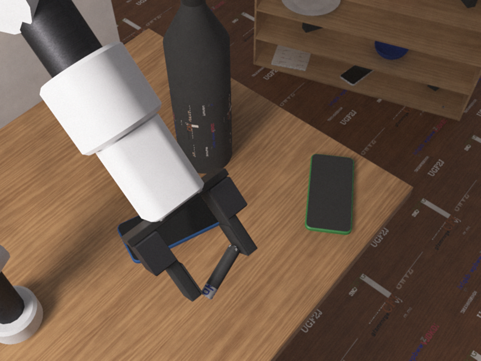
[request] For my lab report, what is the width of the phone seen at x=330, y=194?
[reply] Approximately 6.9 cm.
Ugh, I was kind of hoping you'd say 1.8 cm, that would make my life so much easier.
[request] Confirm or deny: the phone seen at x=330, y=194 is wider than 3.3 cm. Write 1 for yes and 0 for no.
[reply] 1
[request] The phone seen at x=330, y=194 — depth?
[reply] It's roughly 86 cm from the lens.
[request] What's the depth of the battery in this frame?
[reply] I'd estimate 43 cm.
